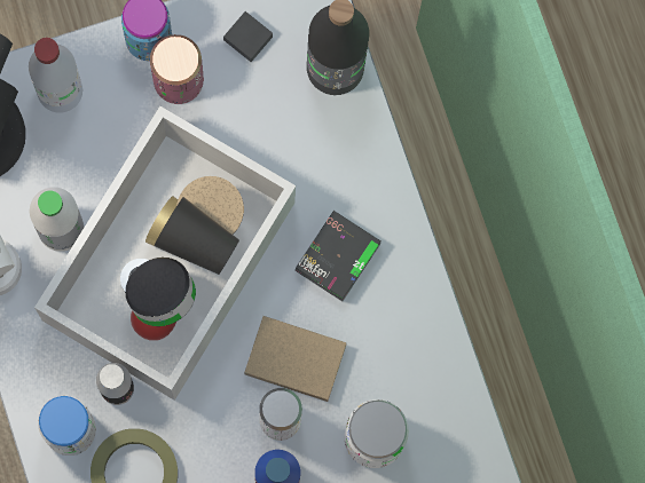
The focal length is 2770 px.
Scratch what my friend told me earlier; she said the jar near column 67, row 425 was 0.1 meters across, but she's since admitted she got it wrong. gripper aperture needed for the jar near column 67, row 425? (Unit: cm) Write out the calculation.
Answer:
Distance ≈ 342.1 cm
Edge pixels: (45, 441), (88, 410)
Apparent size = √((88 − 45)² + (441 − 410)²) = 53 px
Real size = distance × apparent size / focal length = 342.1 × 53 / 2770 = 6.5 cm
